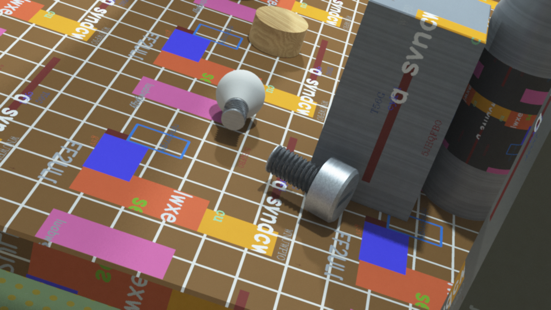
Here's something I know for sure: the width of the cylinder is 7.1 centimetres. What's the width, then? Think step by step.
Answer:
Physical span ≈ 7.1 cm (given)
There's nothing to calculate: the width is 7.1 cm.
